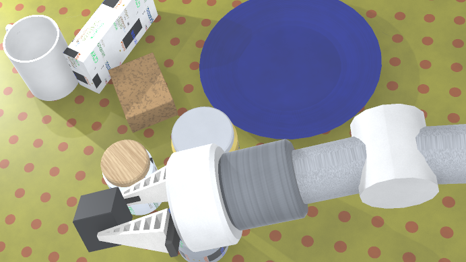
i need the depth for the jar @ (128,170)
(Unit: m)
0.879 meters.
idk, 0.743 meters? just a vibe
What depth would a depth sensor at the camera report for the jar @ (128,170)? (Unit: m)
0.879 meters.
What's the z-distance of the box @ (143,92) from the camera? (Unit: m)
1.014 meters.
